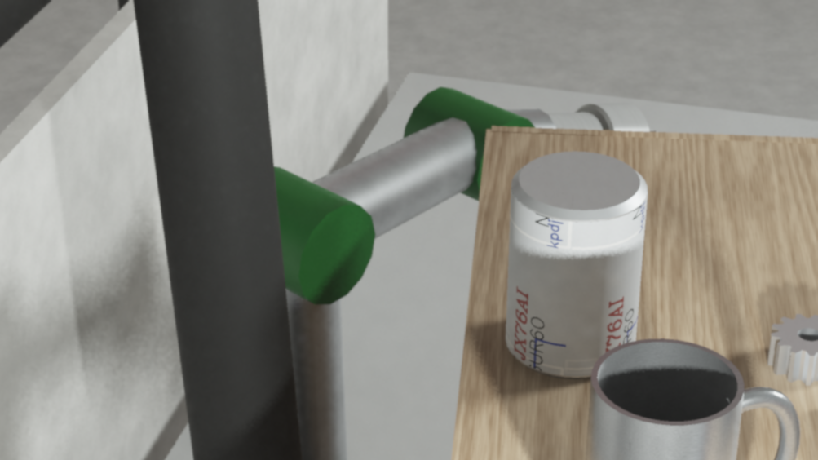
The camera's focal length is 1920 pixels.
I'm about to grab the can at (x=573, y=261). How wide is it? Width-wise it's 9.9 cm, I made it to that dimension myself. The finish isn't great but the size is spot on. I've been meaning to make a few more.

9.9 cm

